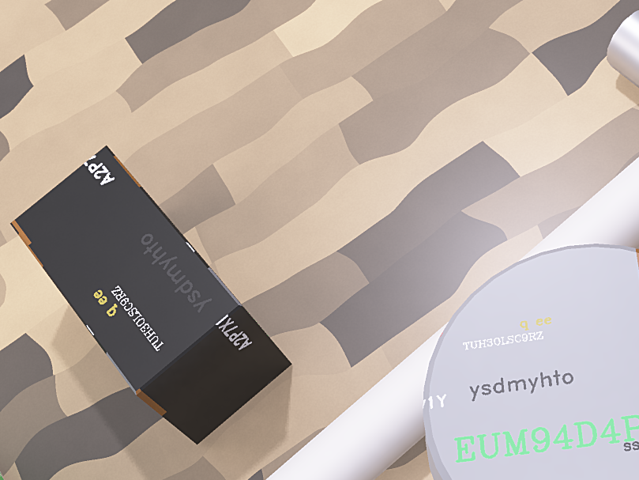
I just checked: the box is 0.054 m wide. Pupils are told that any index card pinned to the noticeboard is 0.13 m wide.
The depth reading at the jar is 0.326 m.
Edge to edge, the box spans 0.054 m.
